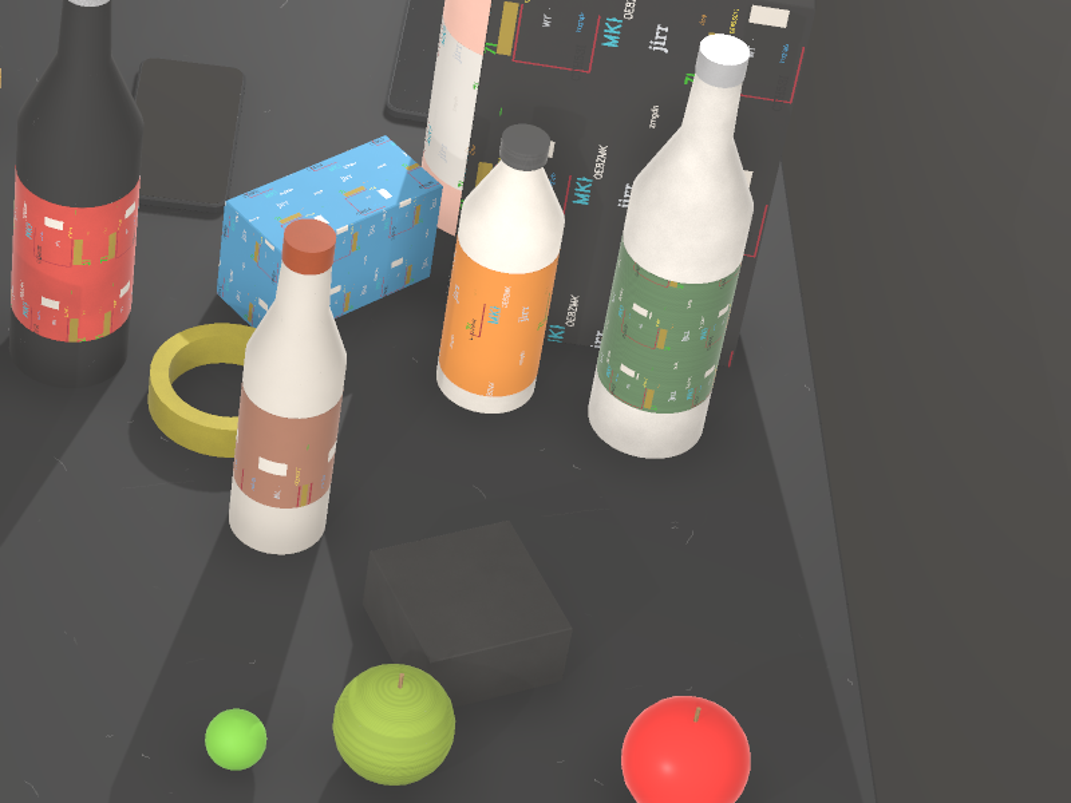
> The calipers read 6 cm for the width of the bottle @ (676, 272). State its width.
6 cm.
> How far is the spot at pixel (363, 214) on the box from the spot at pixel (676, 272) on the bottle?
Approx. 19 cm.
